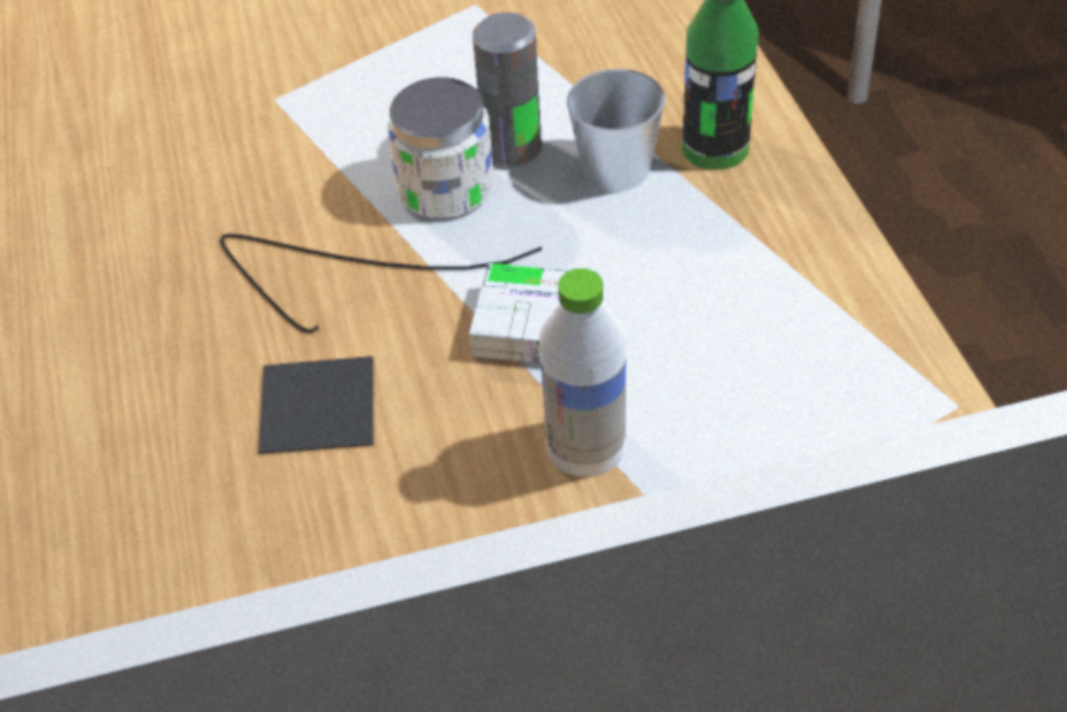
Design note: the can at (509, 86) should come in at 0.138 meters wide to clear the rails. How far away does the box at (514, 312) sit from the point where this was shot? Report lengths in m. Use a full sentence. The distance between the lens and the box at (514, 312) is 1.195 meters.
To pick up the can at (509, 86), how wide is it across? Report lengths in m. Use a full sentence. For the can at (509, 86), the width is 0.05 meters.
